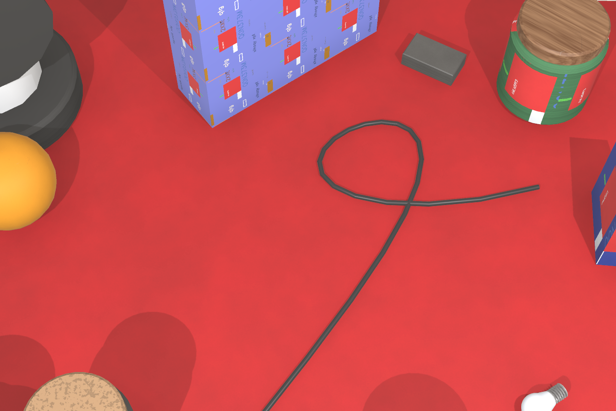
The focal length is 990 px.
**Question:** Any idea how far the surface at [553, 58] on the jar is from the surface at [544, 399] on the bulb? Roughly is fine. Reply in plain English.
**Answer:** Straight line: 27 cm.

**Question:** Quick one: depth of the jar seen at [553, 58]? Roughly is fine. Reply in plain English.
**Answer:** Its depth is about 79 cm.

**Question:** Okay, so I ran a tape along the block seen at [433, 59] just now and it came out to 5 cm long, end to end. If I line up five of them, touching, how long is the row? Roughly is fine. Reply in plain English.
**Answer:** That comes to 25 cm.

